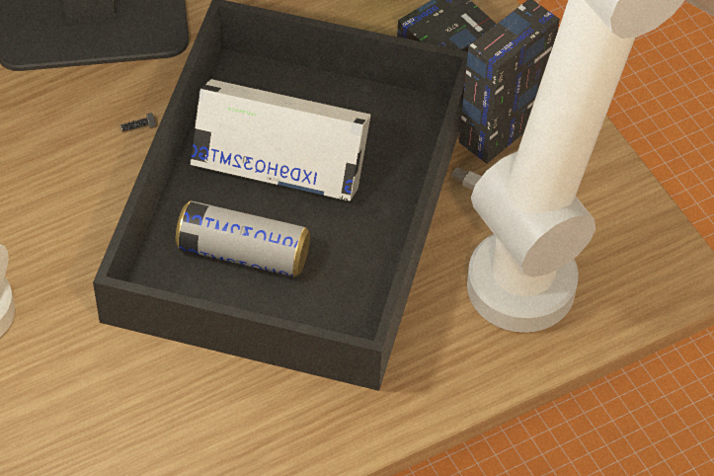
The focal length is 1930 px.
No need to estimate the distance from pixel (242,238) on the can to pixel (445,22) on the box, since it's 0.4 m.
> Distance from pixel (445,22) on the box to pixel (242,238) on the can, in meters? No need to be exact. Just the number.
0.4
